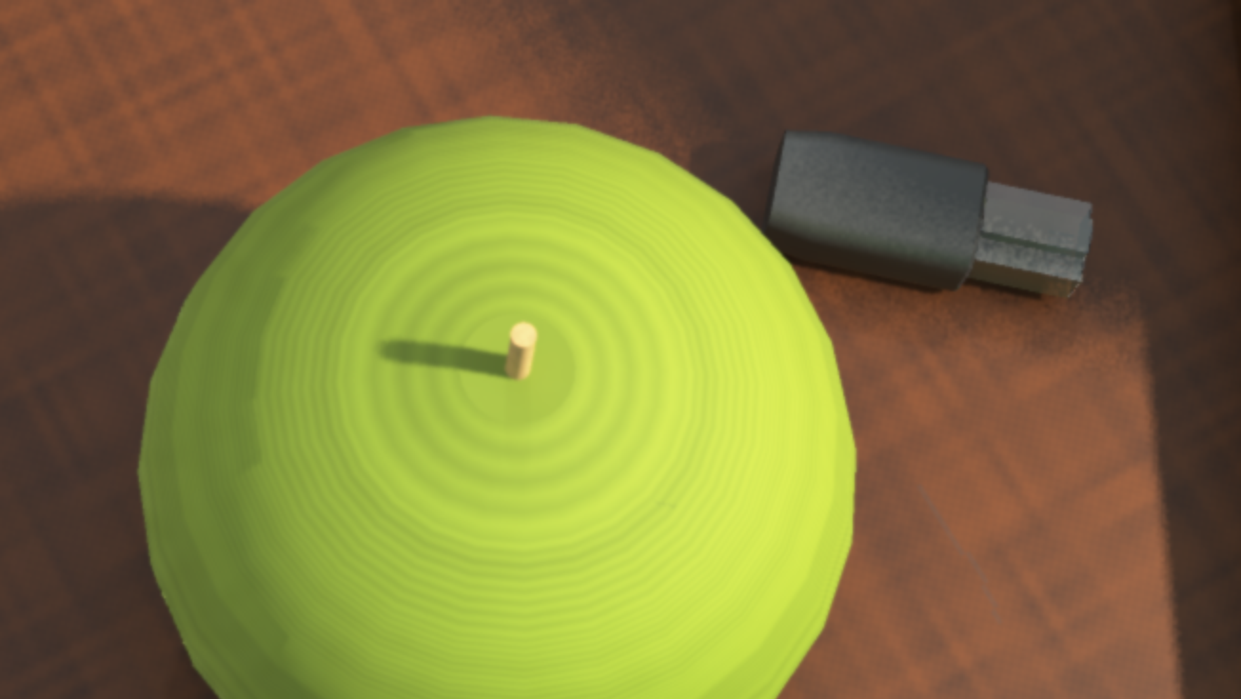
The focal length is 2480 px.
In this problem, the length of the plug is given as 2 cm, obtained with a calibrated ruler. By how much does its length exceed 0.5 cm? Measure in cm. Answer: 1.5 cm.
